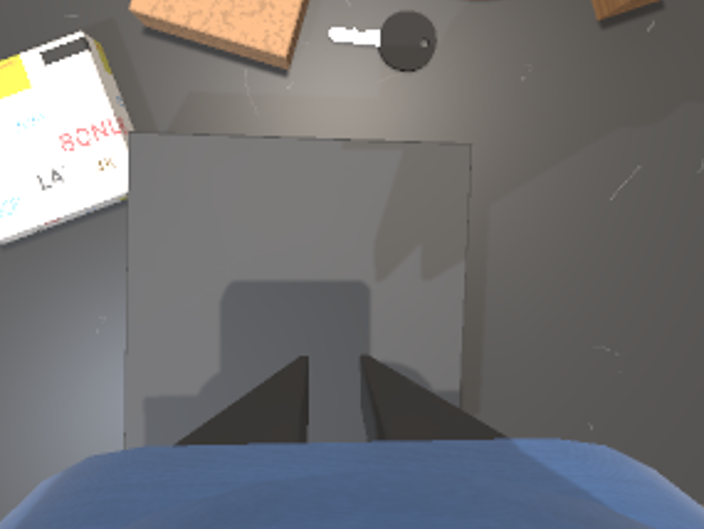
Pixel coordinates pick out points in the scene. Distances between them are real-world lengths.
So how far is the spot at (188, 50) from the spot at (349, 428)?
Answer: That's roughly 0.179 meters.
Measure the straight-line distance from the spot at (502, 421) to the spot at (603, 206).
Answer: Around 0.113 meters.
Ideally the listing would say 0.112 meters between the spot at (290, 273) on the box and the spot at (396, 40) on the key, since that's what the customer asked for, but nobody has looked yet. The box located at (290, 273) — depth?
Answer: The camera is 0.208 meters from the box located at (290, 273).
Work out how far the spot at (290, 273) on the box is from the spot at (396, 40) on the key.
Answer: Looks like 0.117 meters.
